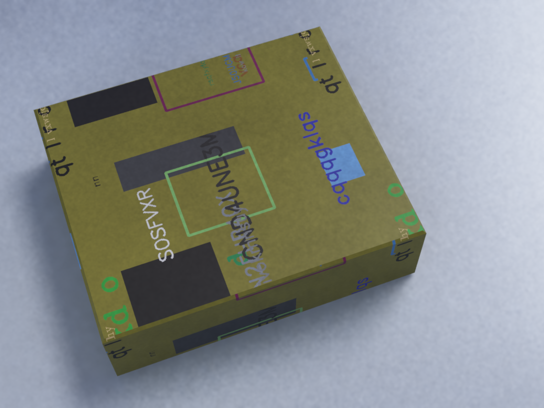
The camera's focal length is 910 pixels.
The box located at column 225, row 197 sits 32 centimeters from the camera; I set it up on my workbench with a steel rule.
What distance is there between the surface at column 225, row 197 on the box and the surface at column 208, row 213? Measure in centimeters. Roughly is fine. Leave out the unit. 1
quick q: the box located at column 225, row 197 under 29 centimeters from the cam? No
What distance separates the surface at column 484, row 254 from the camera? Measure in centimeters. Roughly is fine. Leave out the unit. 35
